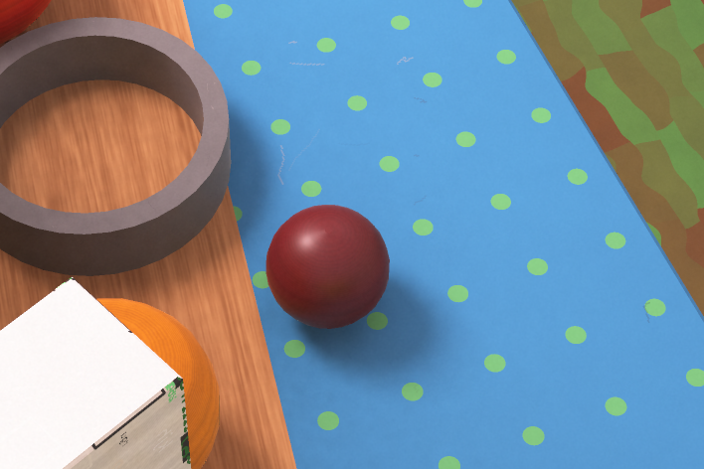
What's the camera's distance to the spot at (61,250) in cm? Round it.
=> Depth: 68 cm.
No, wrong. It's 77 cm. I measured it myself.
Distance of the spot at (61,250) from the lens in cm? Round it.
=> The answer is 77 cm.
